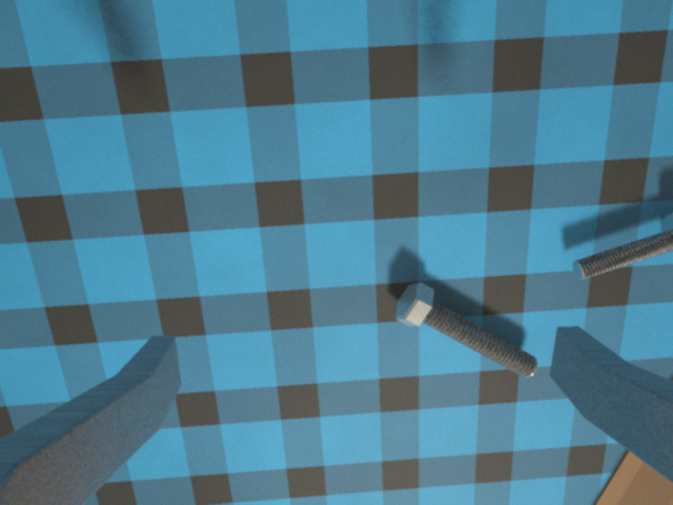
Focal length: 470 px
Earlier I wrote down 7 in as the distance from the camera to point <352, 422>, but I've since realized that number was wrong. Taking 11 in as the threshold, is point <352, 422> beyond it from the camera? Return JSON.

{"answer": false}

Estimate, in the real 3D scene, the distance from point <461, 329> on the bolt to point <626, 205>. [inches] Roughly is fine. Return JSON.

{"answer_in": 3}

